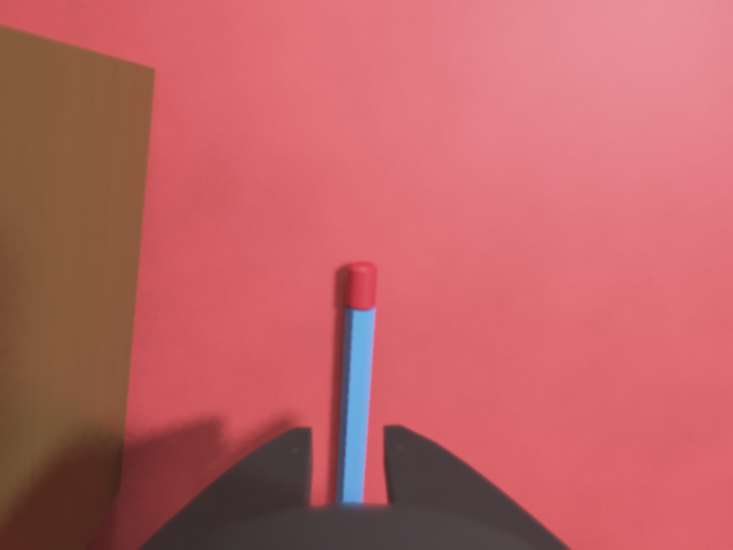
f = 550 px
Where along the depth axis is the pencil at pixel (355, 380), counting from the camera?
The pencil at pixel (355, 380) has a depth from the camera of 5.5 inches.
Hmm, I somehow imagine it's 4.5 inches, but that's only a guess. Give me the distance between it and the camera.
The depth of the pencil at pixel (355, 380) is 5.5 inches.
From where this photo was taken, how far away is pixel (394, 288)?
Pixel (394, 288) has a depth from the camera of 5.5 inches.
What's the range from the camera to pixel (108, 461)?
Measured from the camera, pixel (108, 461) is 5.4 inches away.
